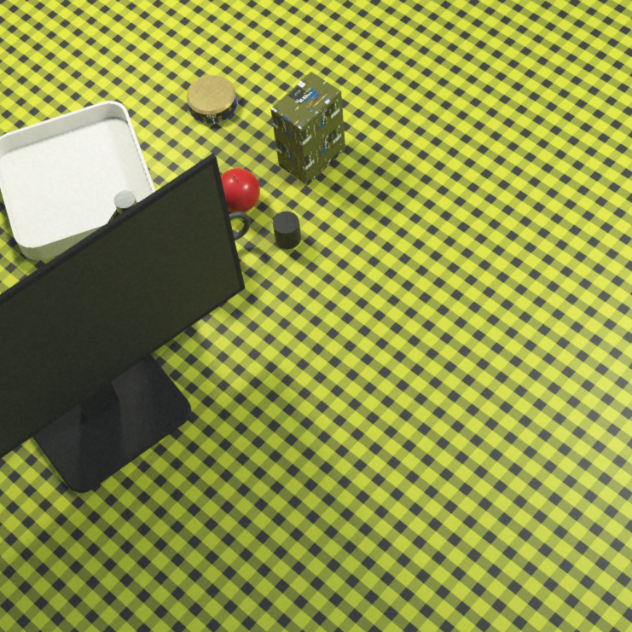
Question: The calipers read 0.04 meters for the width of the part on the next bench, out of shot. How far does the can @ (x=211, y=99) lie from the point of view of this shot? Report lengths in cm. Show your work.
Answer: Physical size ≈ 8.5 cm
Edges: (187, 99), (236, 99)
Size in pixels = 236 - 187 = 49 px
Focal length ≈ 1270 px
Depth = focal length · physical size / size in pixels = 1270 · 8.5 / 49 = 220.3 cm
